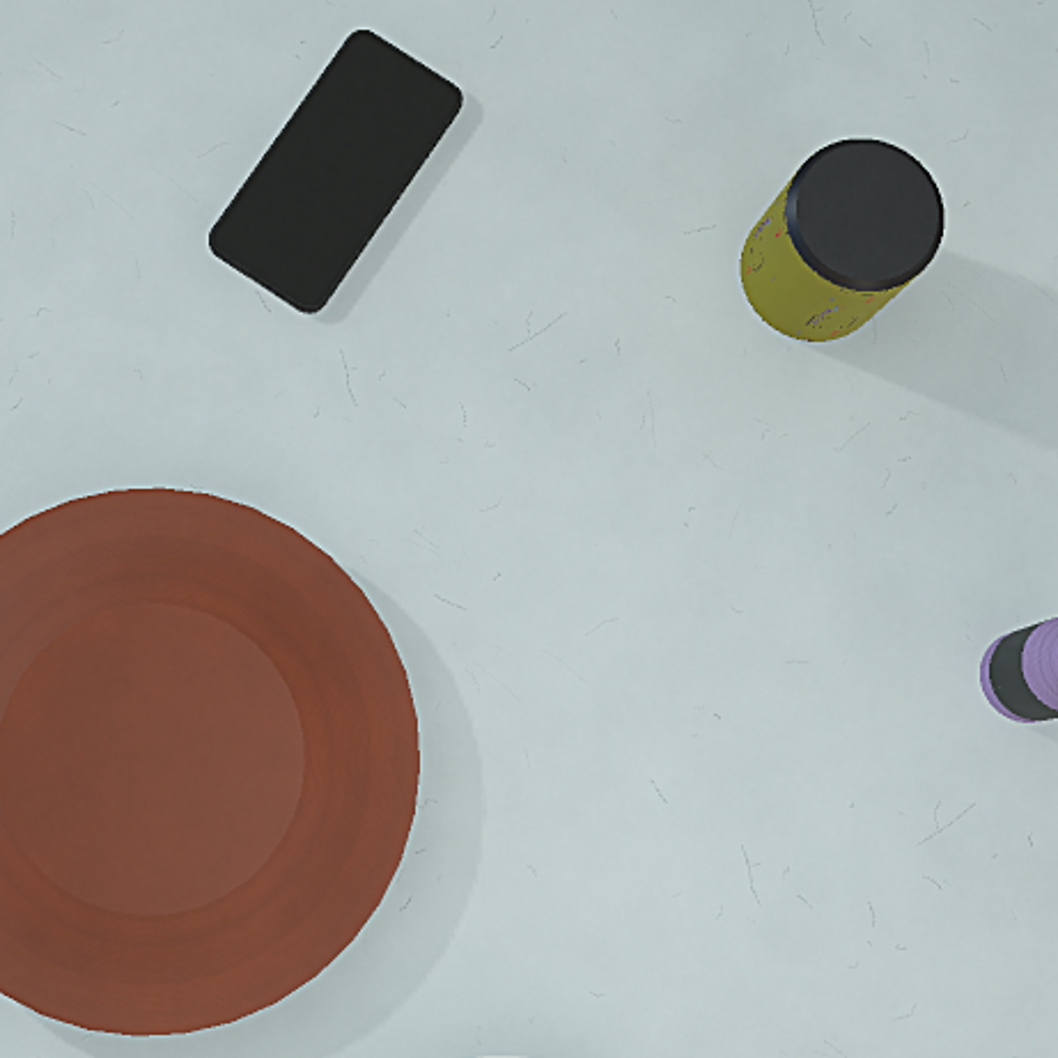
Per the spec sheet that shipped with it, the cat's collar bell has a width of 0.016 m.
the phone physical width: 0.068 m
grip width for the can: 0.069 m
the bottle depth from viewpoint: 1.059 m
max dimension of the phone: 0.143 m
